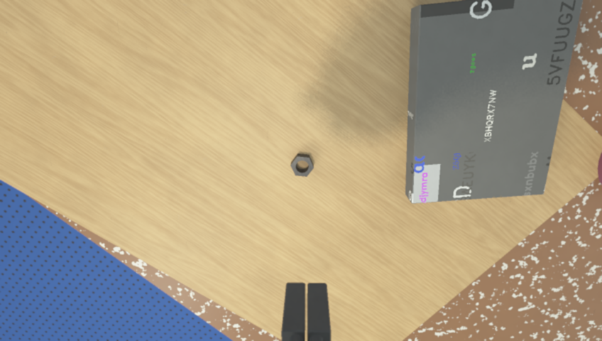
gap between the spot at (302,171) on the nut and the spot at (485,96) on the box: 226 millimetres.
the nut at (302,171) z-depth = 399 millimetres
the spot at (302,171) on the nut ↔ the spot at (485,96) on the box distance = 226 millimetres
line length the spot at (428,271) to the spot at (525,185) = 176 millimetres
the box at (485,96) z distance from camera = 341 millimetres
